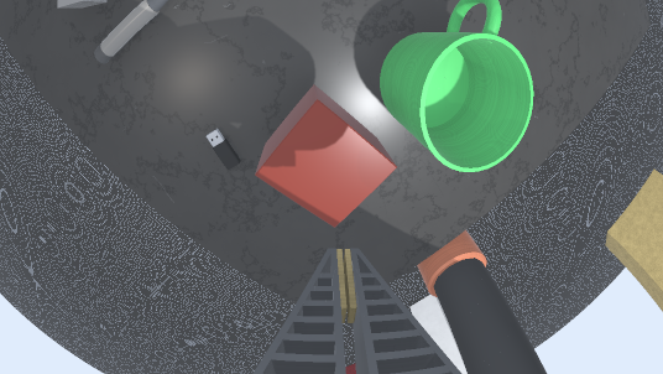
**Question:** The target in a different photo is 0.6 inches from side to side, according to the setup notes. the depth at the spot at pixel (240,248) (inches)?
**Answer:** 11.3 inches

